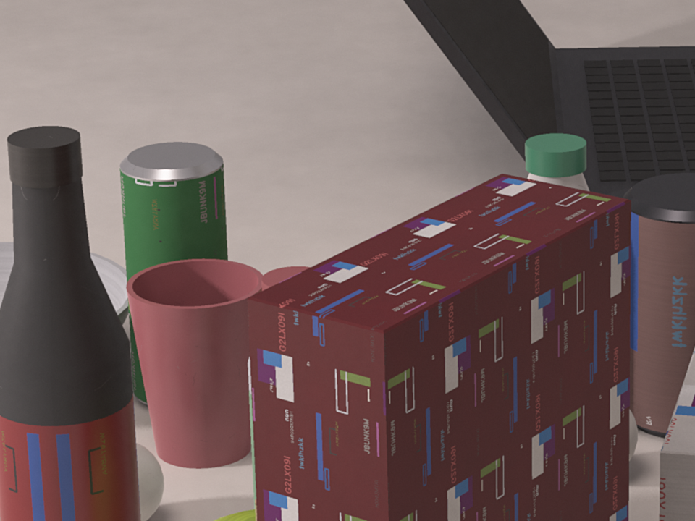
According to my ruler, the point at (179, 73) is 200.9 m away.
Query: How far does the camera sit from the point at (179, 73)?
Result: I think there's been a mix-up: it looks like 200.9cm, not 200.9 m.
